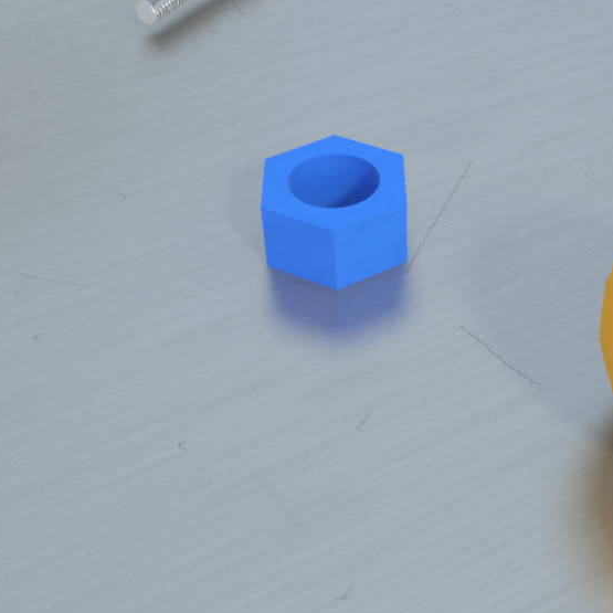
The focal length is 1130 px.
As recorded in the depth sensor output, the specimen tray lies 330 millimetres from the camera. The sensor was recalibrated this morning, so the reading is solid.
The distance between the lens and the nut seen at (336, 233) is 289 millimetres.
